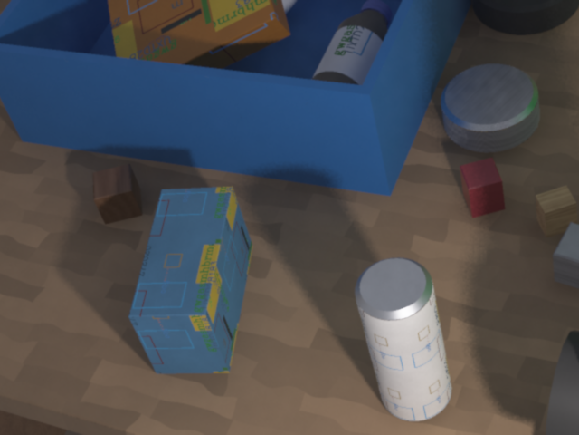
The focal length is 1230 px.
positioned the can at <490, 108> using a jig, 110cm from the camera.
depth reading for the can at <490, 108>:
110cm.
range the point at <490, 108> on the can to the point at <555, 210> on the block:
13.2cm.
